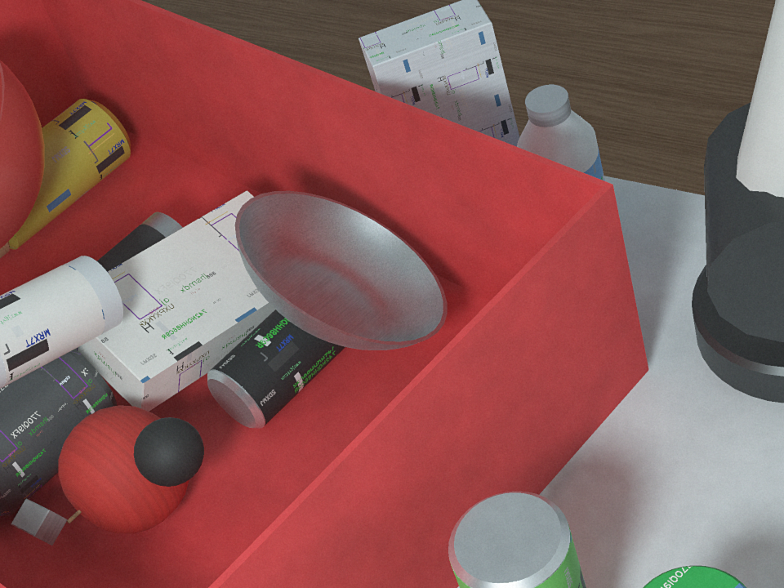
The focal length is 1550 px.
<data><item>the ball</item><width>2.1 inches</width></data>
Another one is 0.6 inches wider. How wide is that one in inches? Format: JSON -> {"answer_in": 2.7}
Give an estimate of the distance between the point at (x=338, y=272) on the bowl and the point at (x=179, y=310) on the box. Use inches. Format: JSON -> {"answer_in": 5.7}
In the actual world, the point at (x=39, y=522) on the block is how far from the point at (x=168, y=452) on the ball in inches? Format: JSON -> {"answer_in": 5.2}
